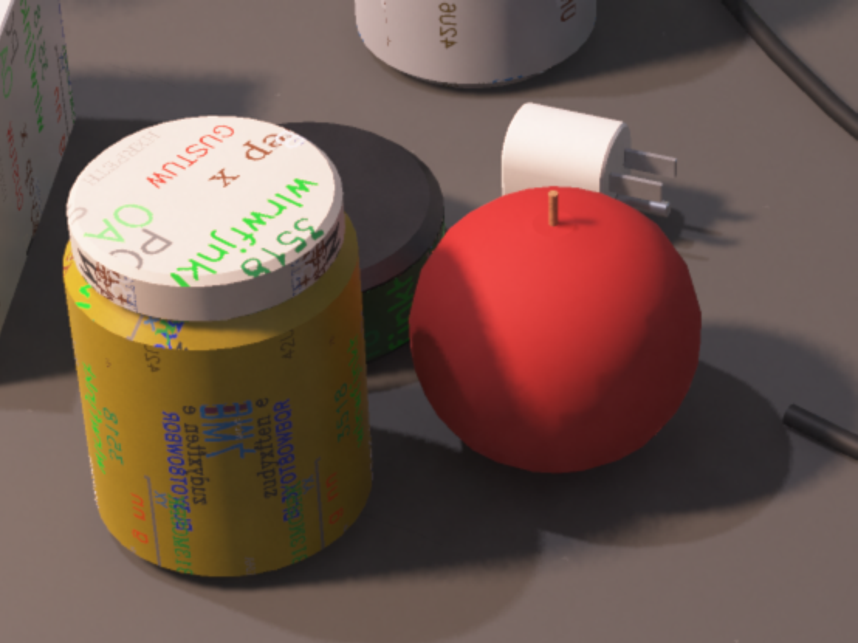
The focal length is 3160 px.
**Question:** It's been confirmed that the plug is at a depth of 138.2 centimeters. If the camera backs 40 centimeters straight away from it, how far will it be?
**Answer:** Going by the figure you gave, it's 178.2 centimeters.

